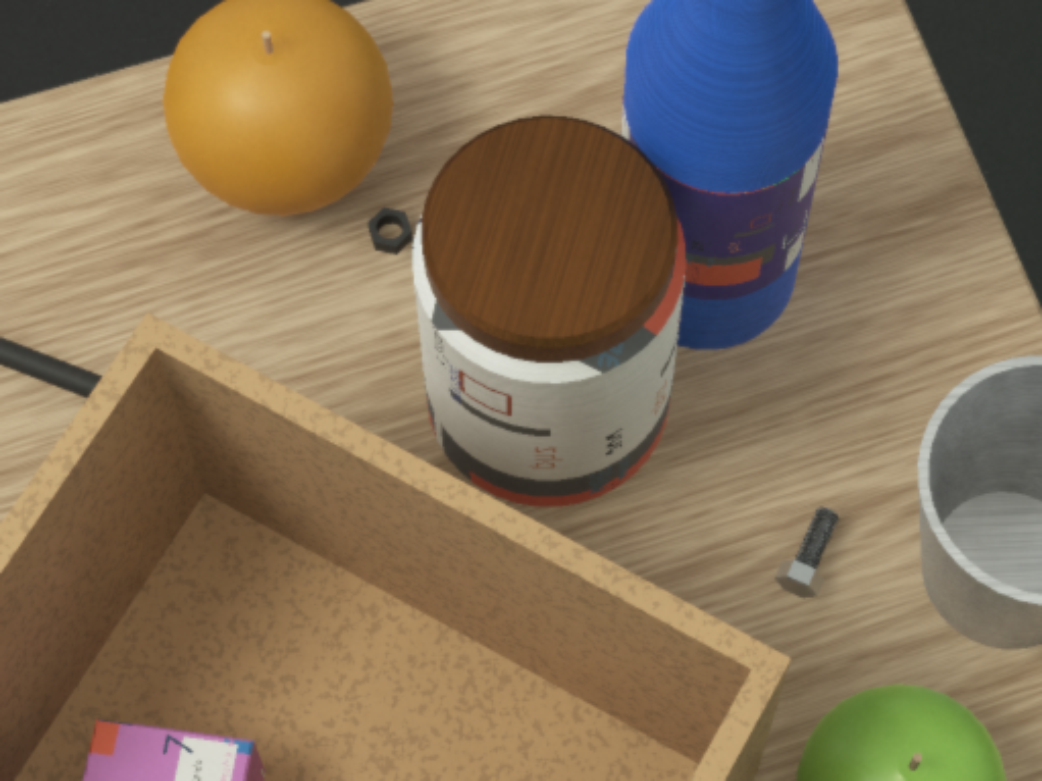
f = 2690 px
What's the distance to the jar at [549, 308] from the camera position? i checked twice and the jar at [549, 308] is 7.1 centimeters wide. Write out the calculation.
True size ≈ 7.1 cm (from the question)
Edge pixels: (419, 311), (680, 311)
Apparent size = 680 - 419 = 261 px
Distance = focal length × true size / apparent size = 2690 × 7.1 / 261 = 73.2 cm
